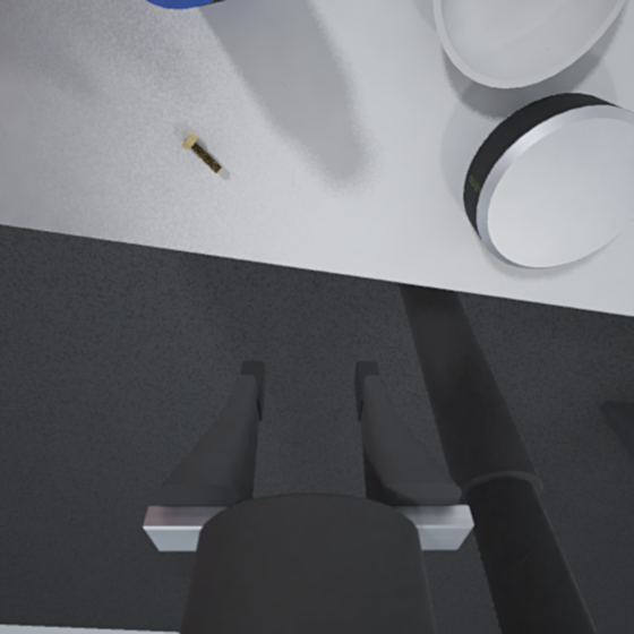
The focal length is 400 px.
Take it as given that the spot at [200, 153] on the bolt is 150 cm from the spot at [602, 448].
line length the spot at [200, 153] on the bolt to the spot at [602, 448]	150 cm
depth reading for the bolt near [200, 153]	16 cm
